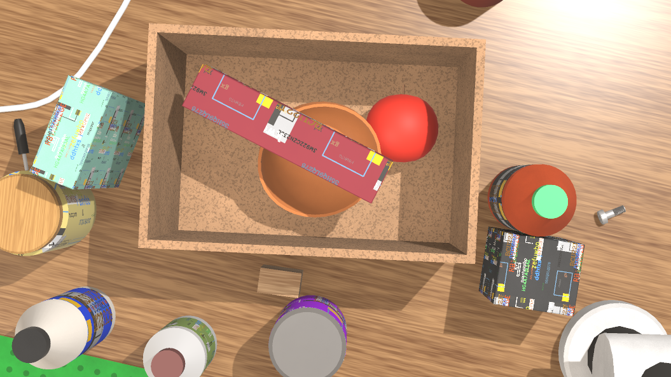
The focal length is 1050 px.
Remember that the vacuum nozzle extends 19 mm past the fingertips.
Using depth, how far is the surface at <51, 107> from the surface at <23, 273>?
Just about 177 mm.
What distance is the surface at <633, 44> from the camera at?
Around 1095 mm.
